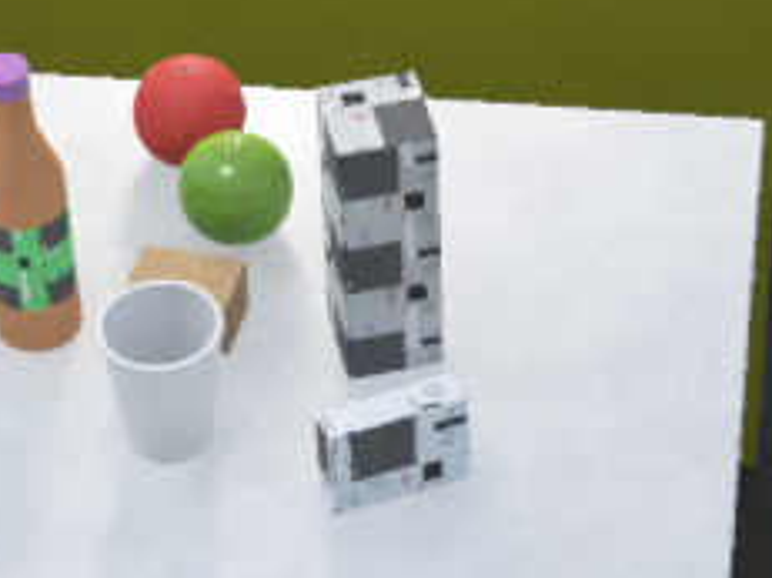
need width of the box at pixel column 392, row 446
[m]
0.1 m
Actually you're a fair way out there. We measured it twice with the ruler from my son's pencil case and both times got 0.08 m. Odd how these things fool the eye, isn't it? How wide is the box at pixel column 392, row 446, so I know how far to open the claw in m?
0.08 m
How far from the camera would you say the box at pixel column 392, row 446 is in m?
1.85 m
